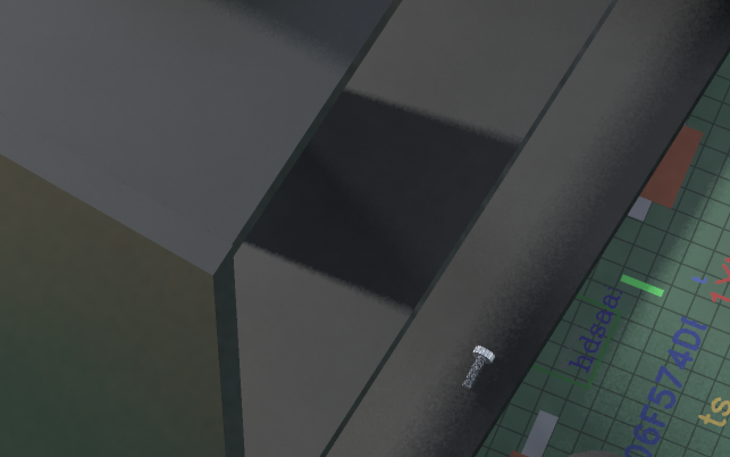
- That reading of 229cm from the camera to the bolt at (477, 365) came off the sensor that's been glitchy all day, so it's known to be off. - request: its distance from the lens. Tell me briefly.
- Close to 200cm.
